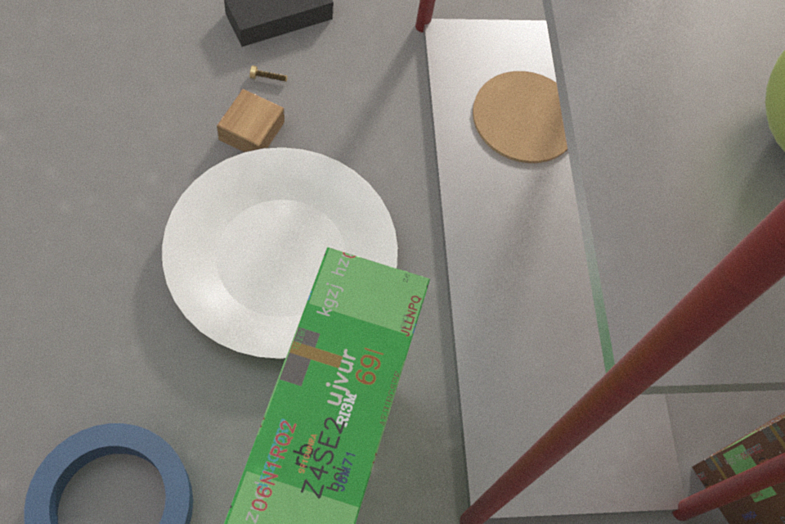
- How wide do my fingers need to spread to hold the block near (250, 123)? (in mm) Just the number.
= 44
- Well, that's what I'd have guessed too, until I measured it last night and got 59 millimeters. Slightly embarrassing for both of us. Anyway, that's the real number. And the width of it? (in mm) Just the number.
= 59
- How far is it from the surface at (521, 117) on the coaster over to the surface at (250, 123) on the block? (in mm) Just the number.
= 316
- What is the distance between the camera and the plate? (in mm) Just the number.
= 947
